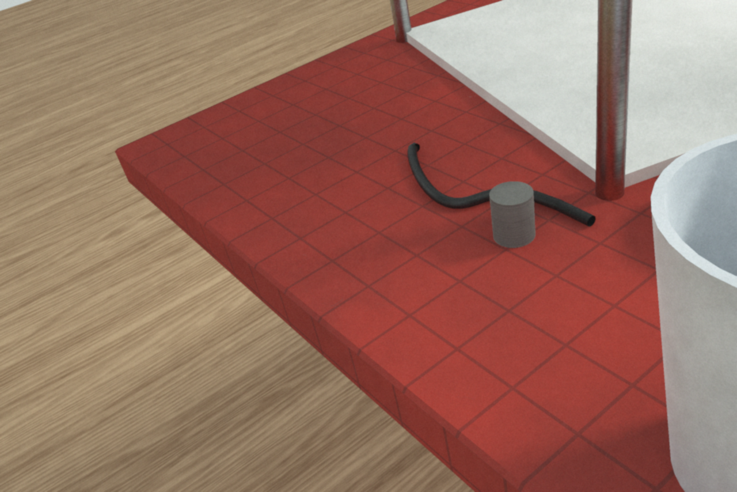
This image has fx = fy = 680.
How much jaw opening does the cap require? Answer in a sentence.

Measured across, the cap comes to 0.019m.

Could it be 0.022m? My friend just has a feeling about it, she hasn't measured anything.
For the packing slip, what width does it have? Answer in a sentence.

The true width of the cap is 0.019m.

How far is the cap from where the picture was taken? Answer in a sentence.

The distance from the camera to the cap is 0.306m.

